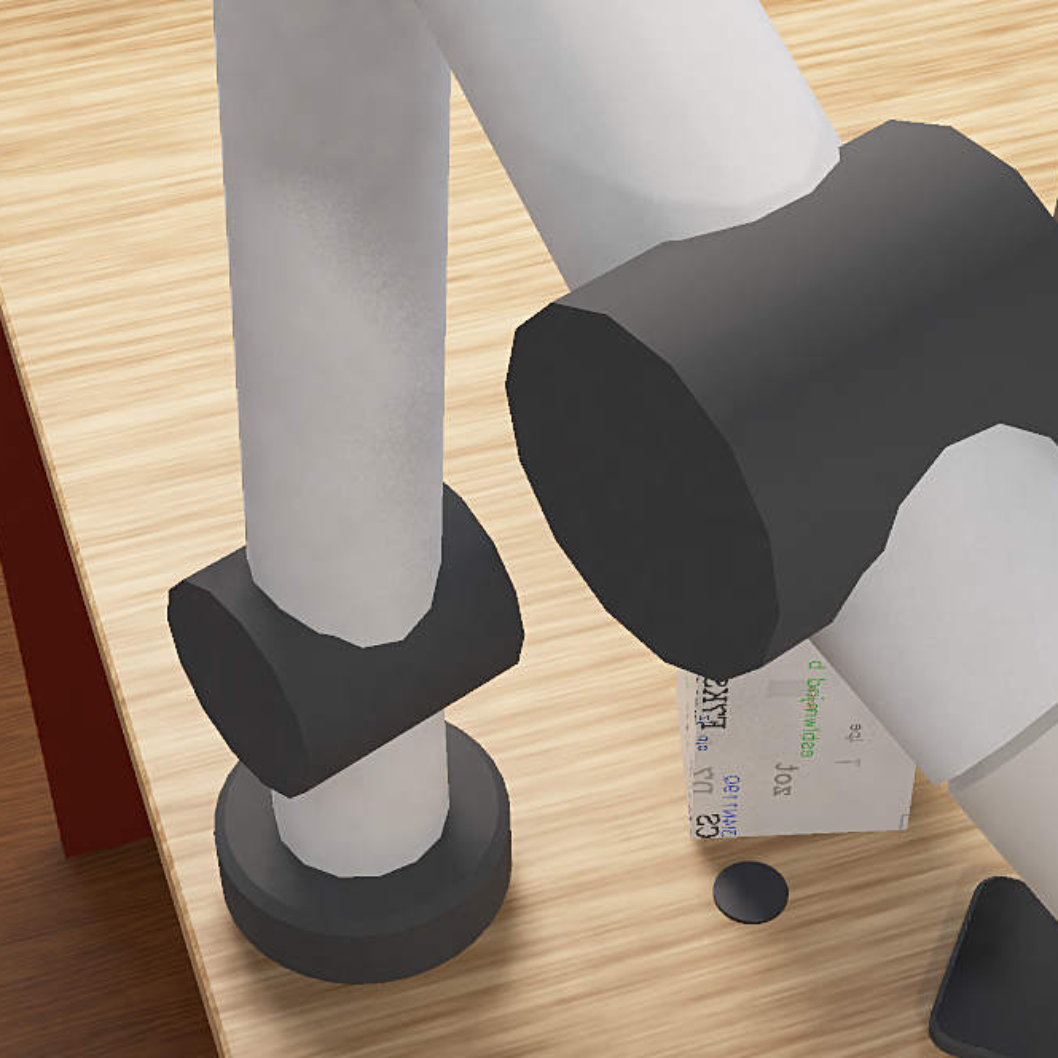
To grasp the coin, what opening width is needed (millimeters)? 26 millimeters
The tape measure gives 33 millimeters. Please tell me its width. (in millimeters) 33 millimeters
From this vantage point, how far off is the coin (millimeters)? 1245 millimeters
